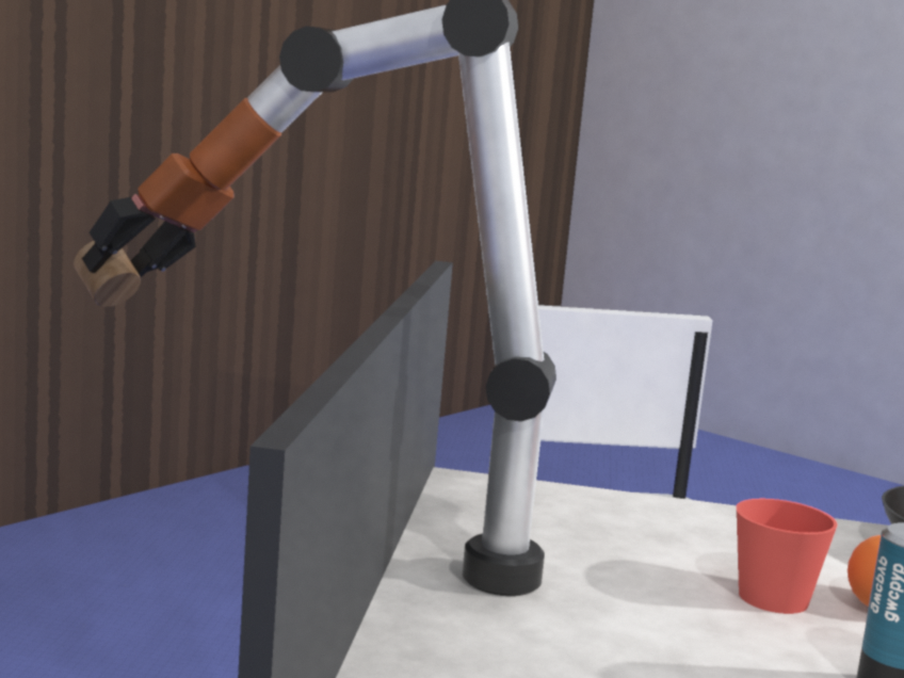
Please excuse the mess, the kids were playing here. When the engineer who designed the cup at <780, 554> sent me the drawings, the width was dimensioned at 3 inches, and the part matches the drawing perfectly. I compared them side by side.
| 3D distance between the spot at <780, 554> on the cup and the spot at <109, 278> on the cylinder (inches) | 25.6 |
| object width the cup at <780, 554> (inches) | 3 |
